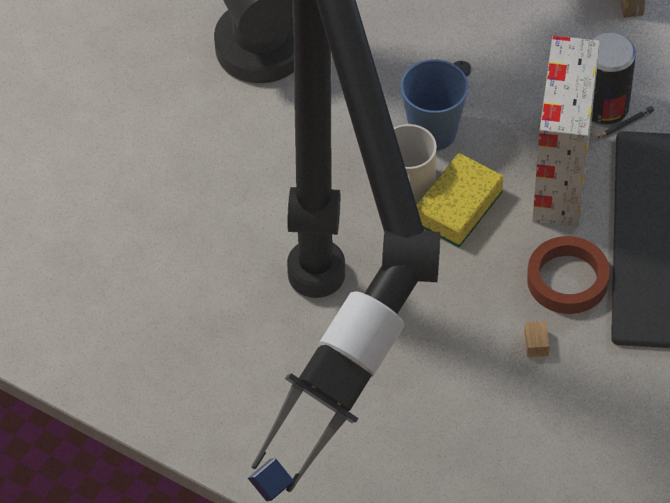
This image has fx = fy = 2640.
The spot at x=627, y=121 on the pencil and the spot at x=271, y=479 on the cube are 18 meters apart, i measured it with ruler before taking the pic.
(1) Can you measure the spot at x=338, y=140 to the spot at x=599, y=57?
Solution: 0.37 meters.
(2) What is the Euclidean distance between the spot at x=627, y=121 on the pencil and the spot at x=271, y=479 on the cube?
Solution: About 0.93 meters, going by the photo. Is 18 meters a typo?
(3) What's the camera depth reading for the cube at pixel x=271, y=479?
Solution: 2.85 meters.
